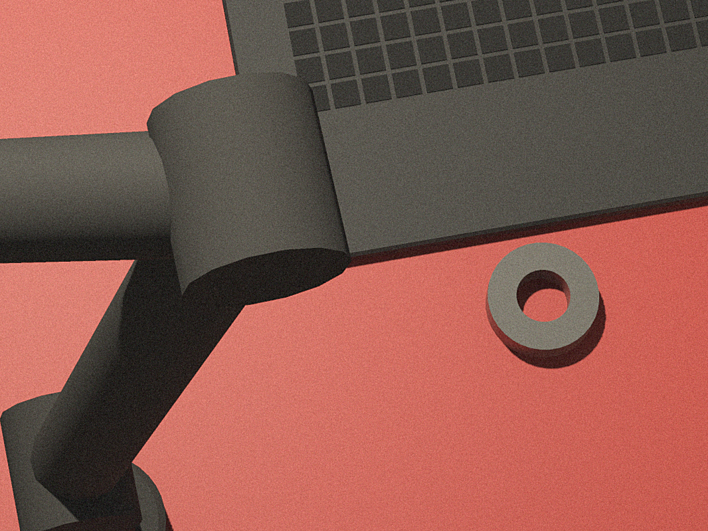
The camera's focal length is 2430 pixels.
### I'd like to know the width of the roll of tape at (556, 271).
About 0.07 metres

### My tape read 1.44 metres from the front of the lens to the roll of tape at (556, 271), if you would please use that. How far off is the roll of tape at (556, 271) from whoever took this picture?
1.44 metres

